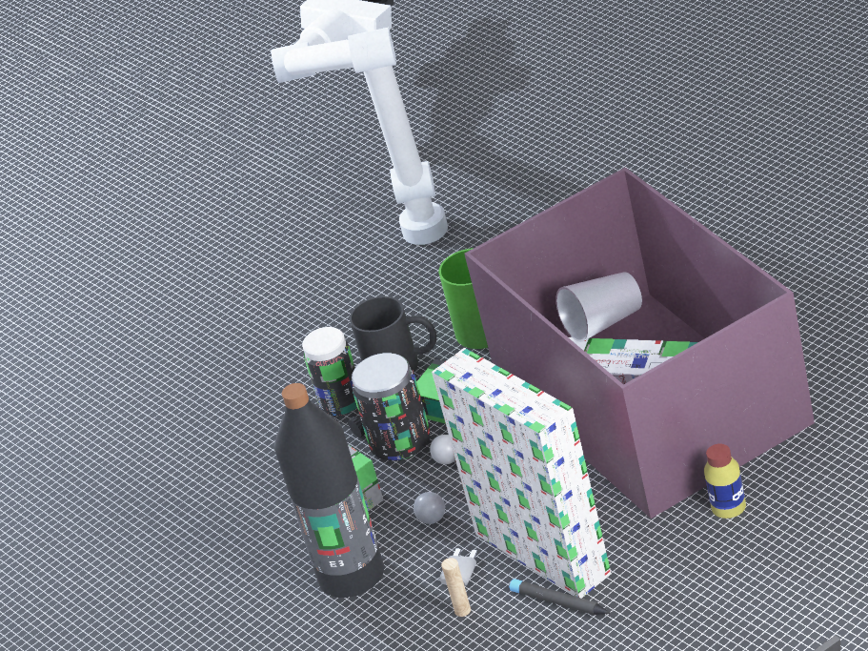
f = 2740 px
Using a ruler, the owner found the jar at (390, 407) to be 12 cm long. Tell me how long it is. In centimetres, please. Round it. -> The true length of the jar at (390, 407), not its pixel size, is 12 cm.
